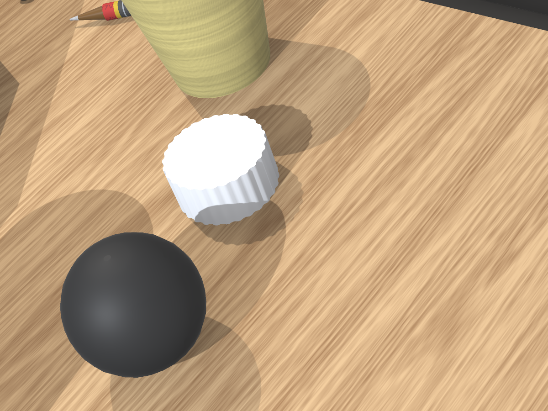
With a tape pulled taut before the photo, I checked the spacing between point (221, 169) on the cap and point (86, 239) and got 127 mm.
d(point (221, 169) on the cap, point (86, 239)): 127 mm
